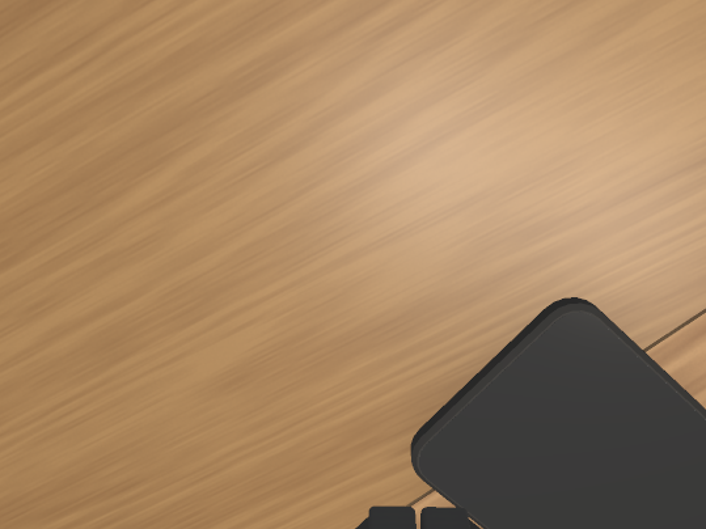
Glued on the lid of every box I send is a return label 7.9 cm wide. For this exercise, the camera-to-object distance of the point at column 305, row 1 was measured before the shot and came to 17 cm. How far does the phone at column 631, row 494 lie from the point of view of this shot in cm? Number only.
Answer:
19
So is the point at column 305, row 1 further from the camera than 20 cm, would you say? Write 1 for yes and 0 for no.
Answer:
0
